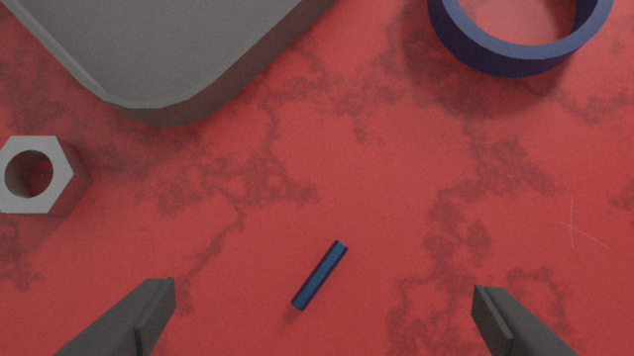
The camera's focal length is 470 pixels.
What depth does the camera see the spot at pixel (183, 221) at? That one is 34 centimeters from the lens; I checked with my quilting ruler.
34 centimeters
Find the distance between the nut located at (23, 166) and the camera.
33.6 centimeters
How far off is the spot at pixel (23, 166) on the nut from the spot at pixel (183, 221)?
11.9 centimeters
